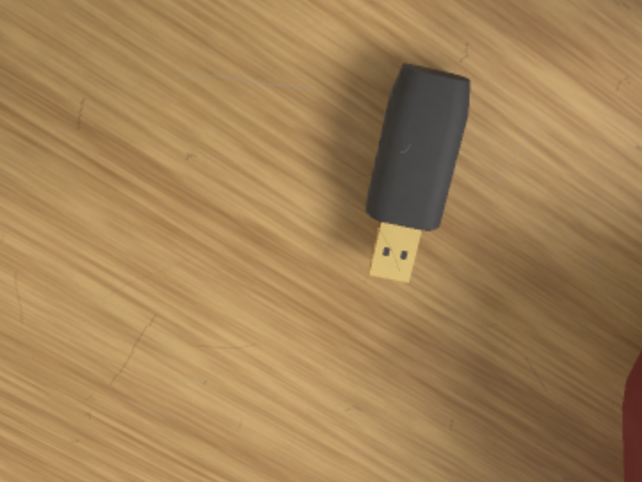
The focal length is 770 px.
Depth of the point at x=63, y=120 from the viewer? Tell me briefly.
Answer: It's 16cm away.
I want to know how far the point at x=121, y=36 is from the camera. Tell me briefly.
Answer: Estimated at 15cm.
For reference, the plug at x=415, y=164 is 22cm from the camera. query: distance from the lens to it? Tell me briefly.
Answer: 22cm, going by the figure you gave.
